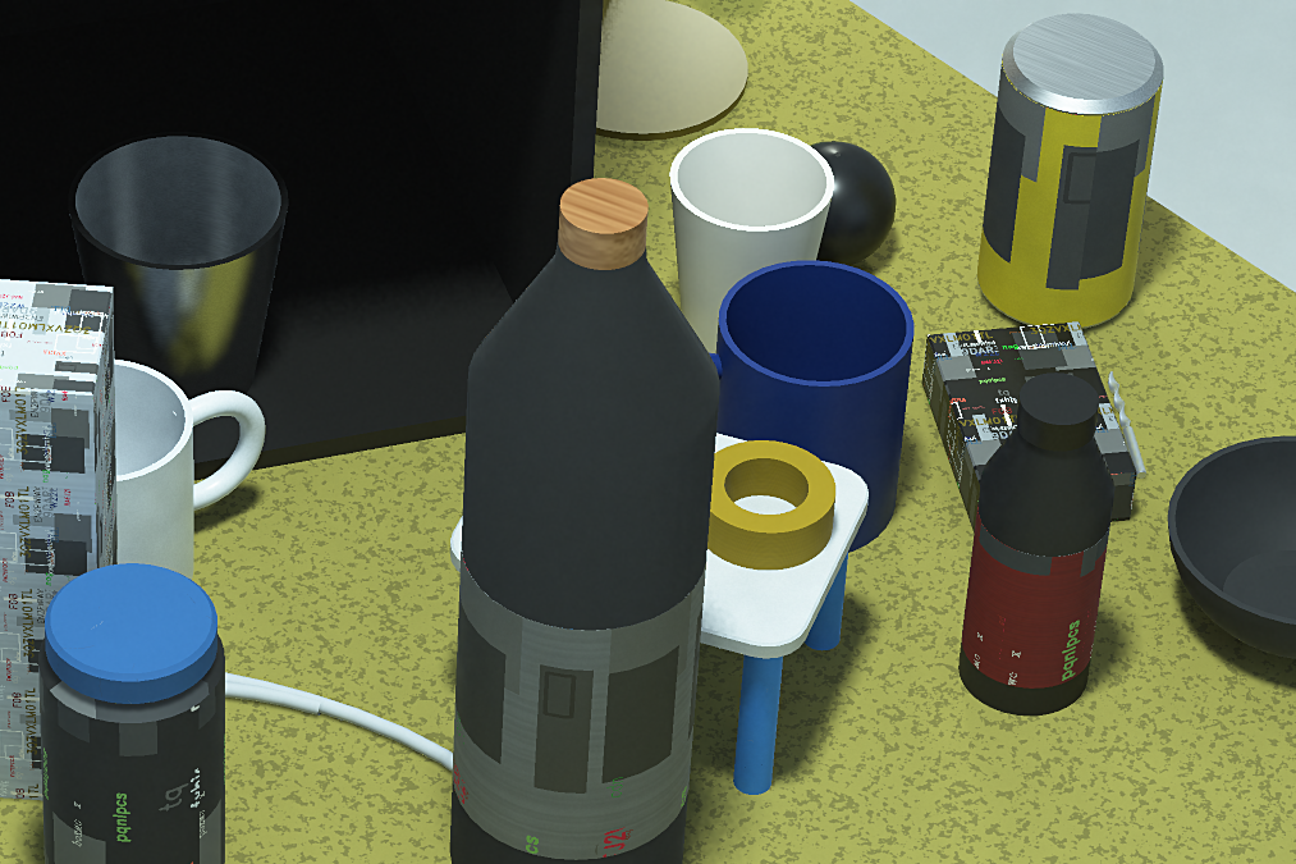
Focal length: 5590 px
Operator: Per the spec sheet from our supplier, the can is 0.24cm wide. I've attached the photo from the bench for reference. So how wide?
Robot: About 7cm, going by the photo. Is 0.24cm a typo?
